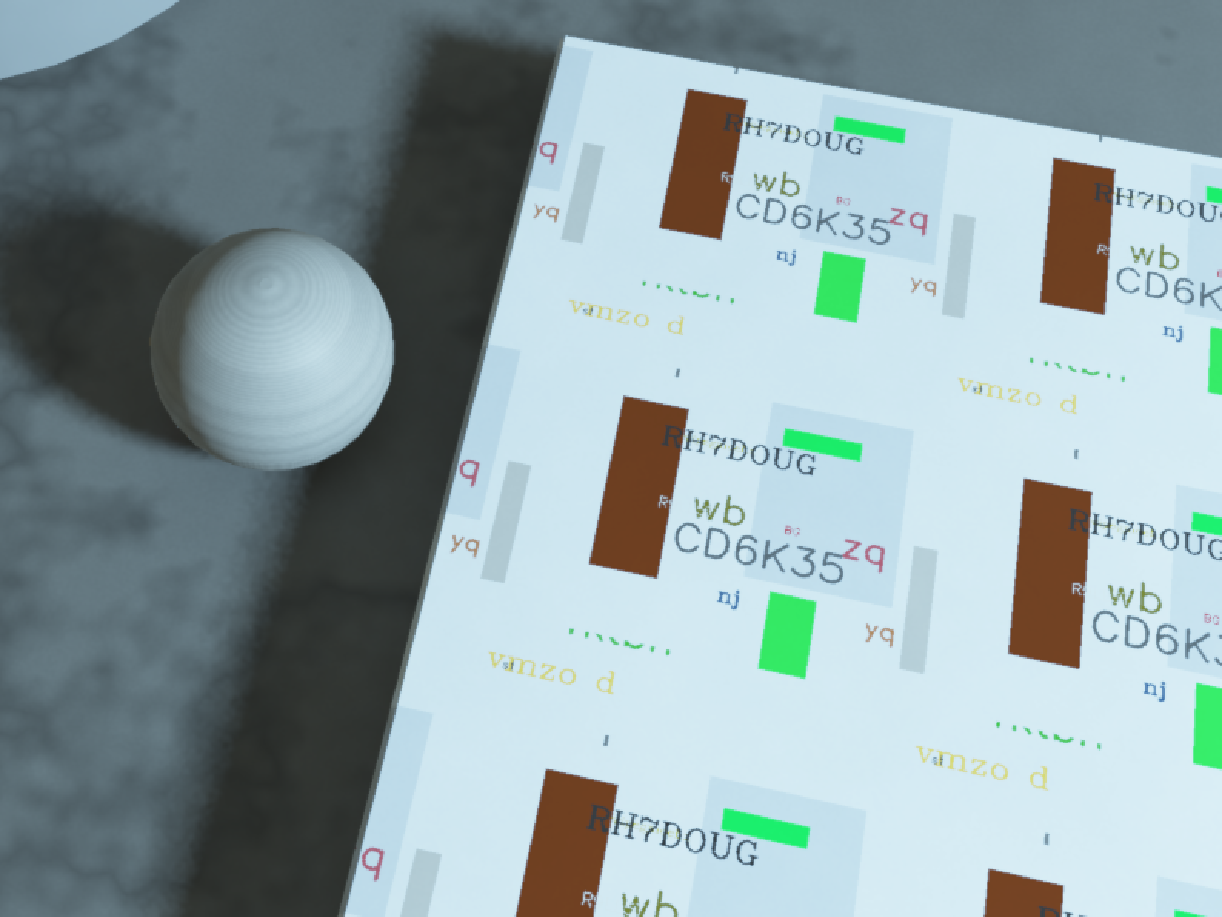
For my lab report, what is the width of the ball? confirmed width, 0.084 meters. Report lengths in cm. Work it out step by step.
Real size = 8.4 cm (your figure)
Answer: 8.4 cm
